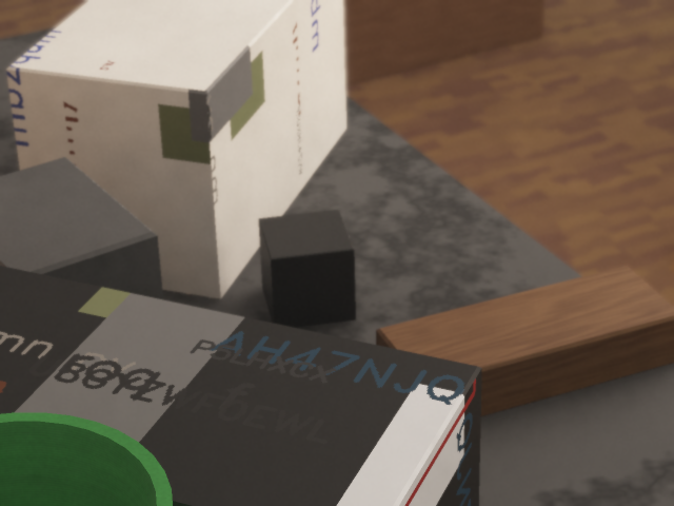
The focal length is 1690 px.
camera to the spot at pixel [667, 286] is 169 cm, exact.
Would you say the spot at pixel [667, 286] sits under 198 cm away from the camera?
Yep

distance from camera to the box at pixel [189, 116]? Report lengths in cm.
40

